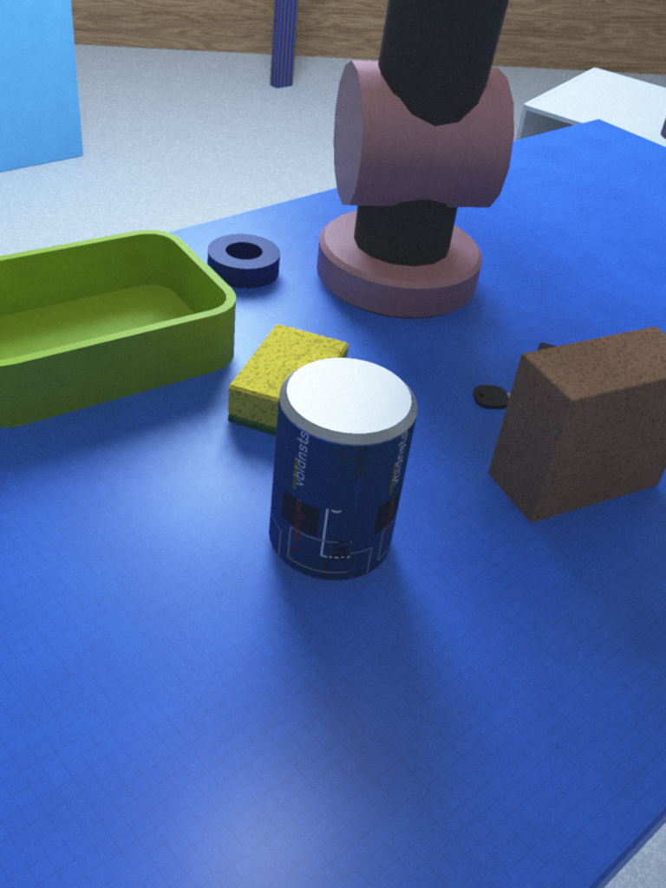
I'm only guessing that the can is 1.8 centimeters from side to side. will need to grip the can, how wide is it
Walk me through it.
Depth ≈ 48.5 cm
Opposite edges: (275, 456), (403, 482)
Size in the image = sqrt((403 - 275)^2 + (482 - 456)^2) = 131 px
Focal length ≈ 900 px
Actual size = depth * size in the image / focal length = 48.5 * 131 / 900 = 7.1 cm
